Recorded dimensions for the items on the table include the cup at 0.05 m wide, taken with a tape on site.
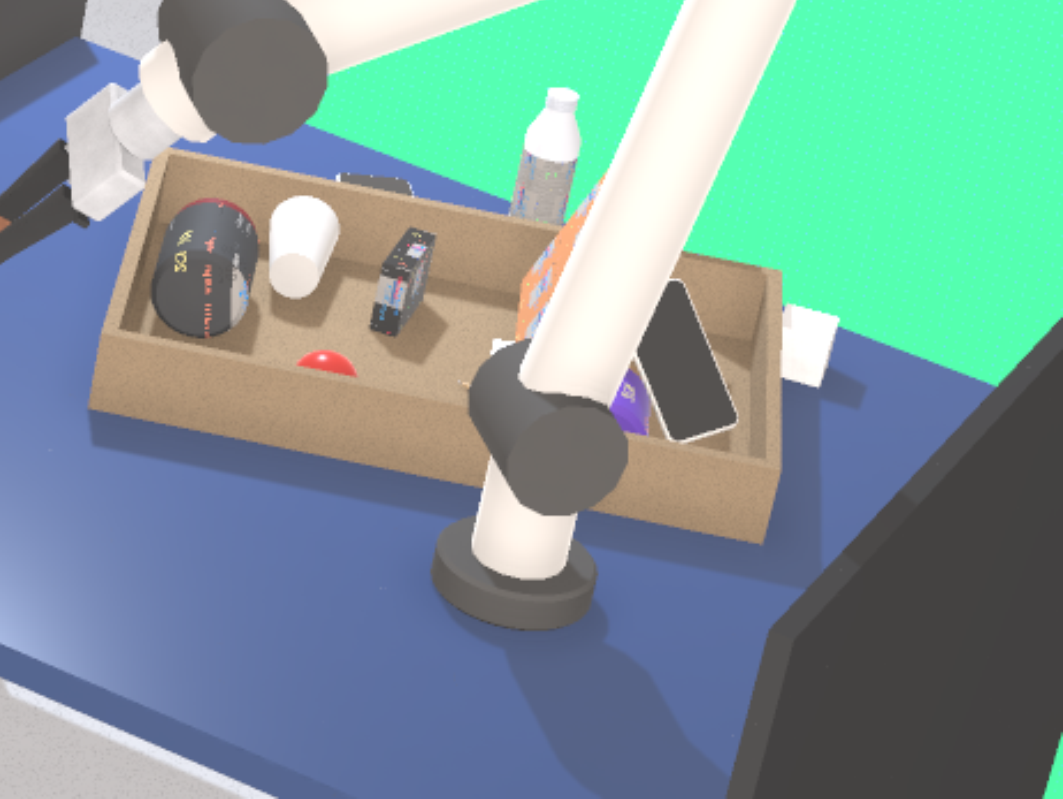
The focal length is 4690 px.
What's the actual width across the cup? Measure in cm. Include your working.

True size ≈ 5.0 cm (from the question)
There's nothing to calculate: the width is 5.0 cm.
